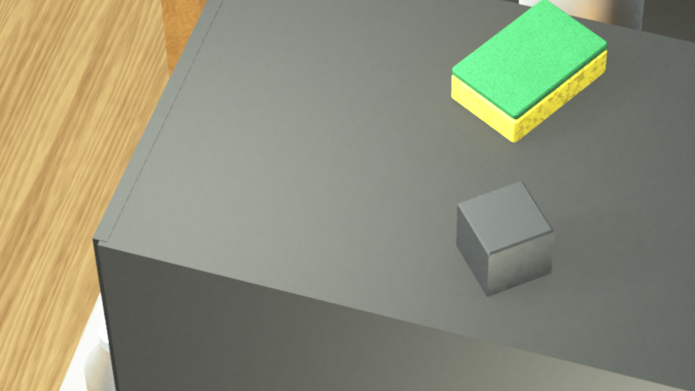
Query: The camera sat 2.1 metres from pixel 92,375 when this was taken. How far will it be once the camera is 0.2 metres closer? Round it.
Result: 1.9 metres
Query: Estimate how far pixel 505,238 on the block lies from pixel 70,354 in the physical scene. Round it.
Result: 2 metres
